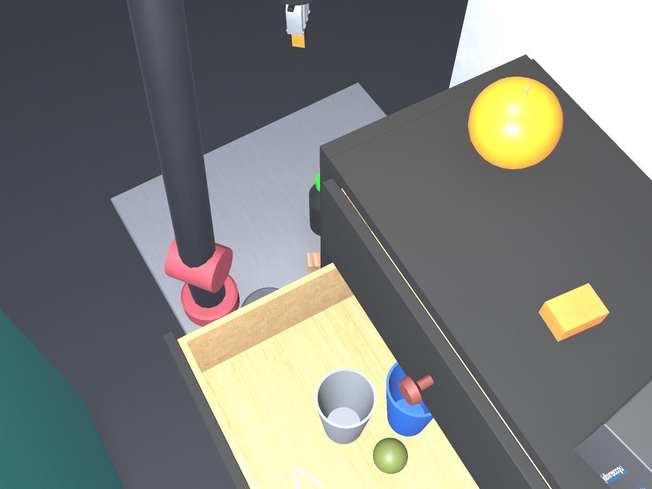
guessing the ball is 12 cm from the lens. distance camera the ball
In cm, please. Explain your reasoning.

Real size ≈ 3.9 cm
Edge pixels: (372, 455), (407, 455)
Apparent size = 407 − 372 = 35 px
Focal length ≈ 710 px
Depth = focal length × real size ÷ apparent size = 710 × 3.9 ÷ 35 = 79.1 cm
